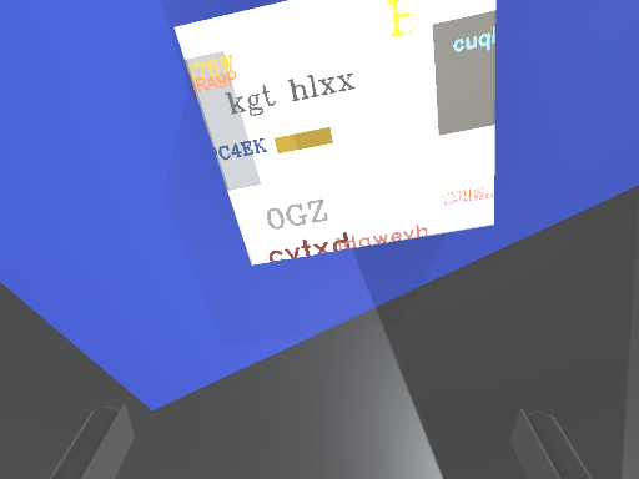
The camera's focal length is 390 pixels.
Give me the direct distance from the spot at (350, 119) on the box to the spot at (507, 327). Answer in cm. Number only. 10.9
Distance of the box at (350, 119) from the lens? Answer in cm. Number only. 9.4
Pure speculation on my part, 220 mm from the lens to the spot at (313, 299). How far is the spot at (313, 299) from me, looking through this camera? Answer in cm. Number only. 14.7
